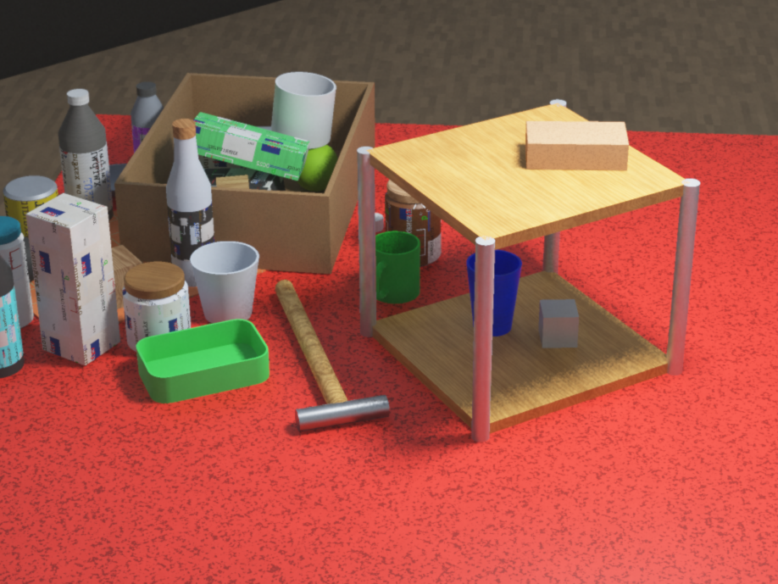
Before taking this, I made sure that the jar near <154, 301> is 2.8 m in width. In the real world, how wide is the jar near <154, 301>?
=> 2.8 m can't be right. It looks like about 0.08 m.
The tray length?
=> Approx. 0.16 m.
